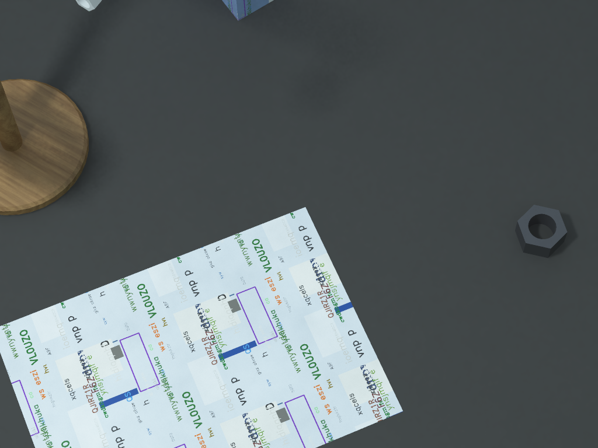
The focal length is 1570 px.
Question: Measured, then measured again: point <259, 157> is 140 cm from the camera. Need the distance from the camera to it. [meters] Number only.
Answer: 1.4

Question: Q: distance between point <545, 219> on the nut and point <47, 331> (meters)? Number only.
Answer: 0.44

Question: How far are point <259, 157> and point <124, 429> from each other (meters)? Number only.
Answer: 0.27

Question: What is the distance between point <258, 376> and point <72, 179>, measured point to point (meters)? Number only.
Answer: 0.24

